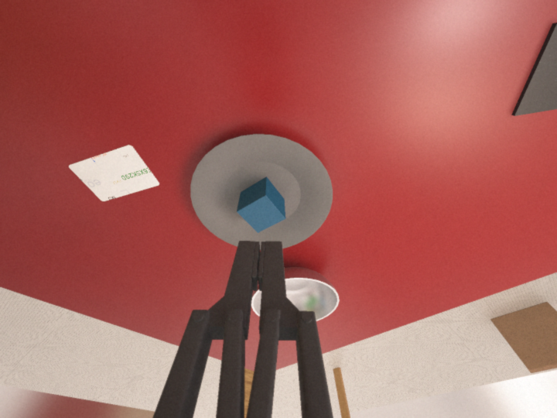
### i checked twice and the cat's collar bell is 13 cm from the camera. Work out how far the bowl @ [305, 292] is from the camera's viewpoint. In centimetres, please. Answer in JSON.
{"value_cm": 42.1}

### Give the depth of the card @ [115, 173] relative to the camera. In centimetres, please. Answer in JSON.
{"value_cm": 26.8}

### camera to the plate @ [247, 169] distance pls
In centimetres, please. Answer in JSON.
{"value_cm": 26.5}

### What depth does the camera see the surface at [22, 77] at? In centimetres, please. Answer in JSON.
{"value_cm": 20.7}

